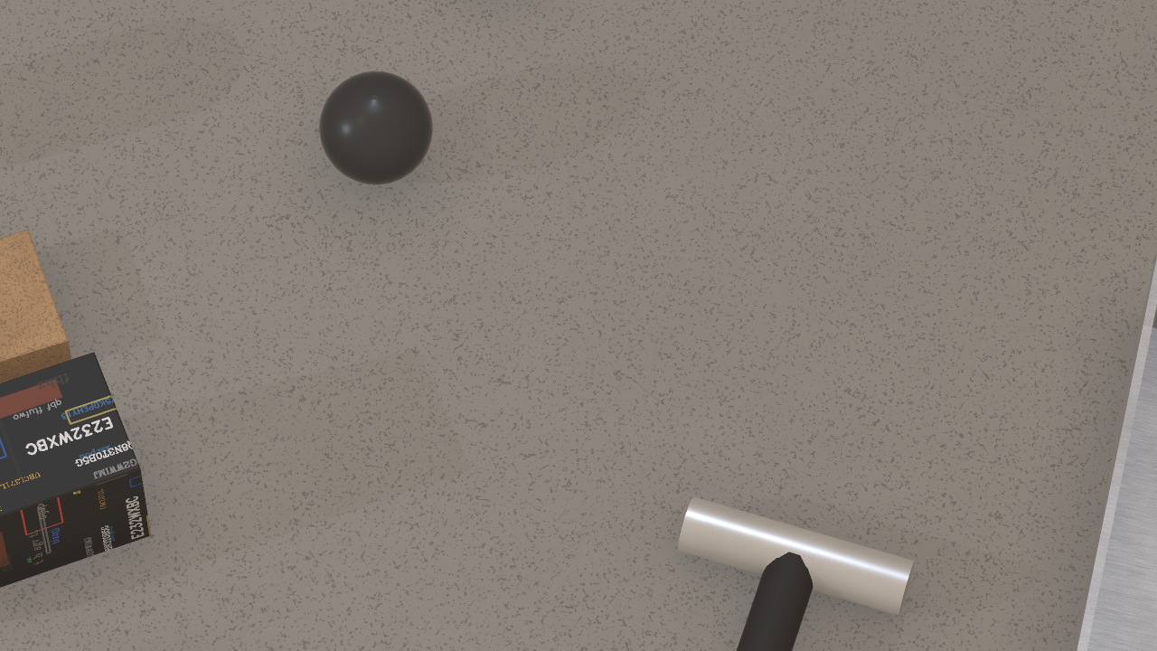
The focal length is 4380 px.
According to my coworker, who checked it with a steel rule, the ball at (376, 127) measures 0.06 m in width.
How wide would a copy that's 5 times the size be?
0.3 m

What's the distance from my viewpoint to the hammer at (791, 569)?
around 2.22 m

